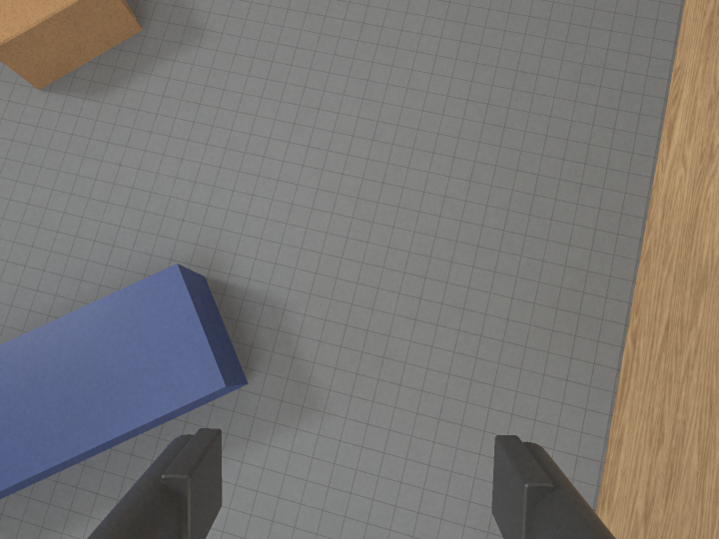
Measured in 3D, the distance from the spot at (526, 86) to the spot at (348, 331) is 15 centimetres.
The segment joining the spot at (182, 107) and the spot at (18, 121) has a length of 9 centimetres.
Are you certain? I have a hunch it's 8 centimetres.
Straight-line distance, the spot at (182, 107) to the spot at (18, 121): 9 centimetres.
